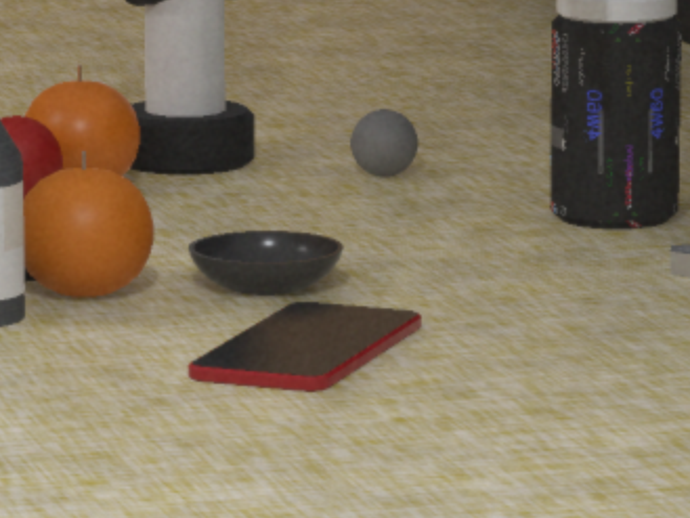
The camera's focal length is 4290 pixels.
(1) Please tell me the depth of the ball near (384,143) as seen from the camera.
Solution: Roughly 2.69 m from the viewpoint.
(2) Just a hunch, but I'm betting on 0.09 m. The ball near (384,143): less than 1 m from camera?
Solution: No.
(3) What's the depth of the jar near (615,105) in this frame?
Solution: Close to 2.54 m.
